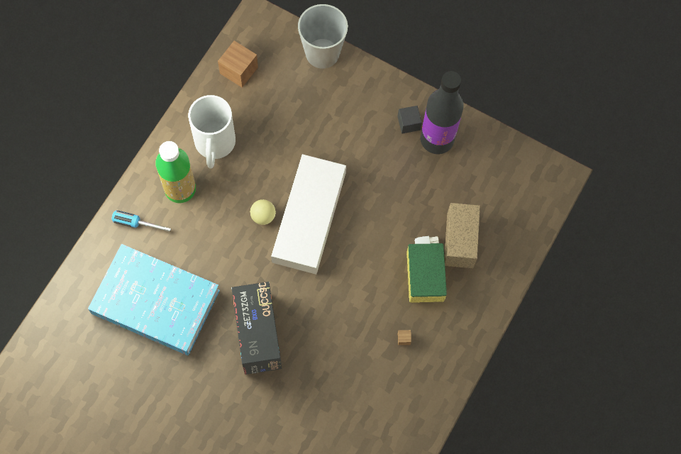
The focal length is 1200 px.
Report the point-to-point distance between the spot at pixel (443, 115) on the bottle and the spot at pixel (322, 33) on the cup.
About 0.32m.
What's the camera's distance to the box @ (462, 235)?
I'd estimate 1.99m.
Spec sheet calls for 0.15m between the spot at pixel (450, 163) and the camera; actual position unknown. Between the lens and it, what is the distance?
Roughly 2.09m from the viewpoint.
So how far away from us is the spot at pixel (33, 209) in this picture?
About 2.95m.
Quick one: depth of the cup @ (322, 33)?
I'd estimate 2.15m.
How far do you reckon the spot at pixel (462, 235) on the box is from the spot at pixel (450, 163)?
Just about 0.16m.
